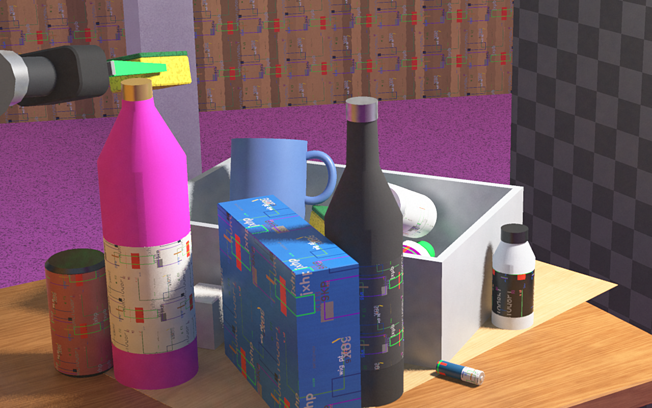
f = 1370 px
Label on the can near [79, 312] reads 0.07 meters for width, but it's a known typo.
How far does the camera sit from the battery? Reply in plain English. The battery sits about 1.39 meters away.
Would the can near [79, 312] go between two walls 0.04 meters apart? no
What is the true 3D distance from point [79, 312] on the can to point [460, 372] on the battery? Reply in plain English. Approximately 0.39 meters.
